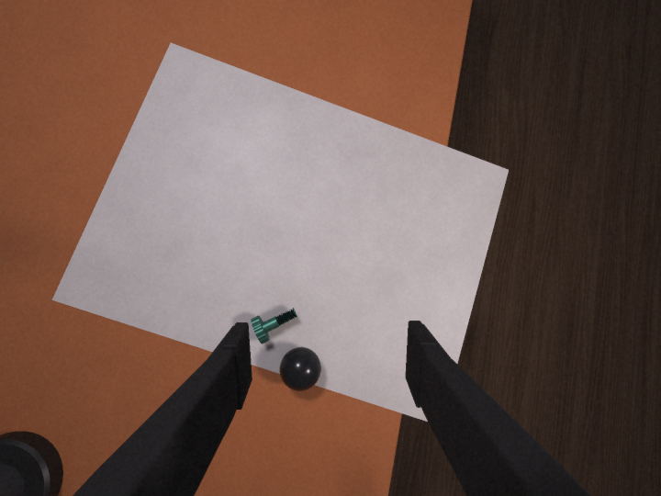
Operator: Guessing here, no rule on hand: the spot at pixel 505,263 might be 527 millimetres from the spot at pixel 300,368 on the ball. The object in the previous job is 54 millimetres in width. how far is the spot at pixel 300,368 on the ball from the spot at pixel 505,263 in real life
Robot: 1319 millimetres
